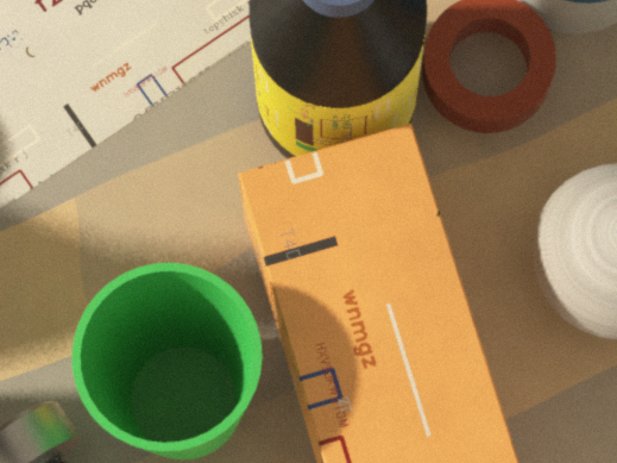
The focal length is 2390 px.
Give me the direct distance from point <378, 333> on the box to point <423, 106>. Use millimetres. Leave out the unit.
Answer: 131
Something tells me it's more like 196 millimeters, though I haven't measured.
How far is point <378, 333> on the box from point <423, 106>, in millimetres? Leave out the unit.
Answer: 131
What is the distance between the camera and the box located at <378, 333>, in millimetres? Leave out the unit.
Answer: 859
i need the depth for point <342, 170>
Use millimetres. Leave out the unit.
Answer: 872
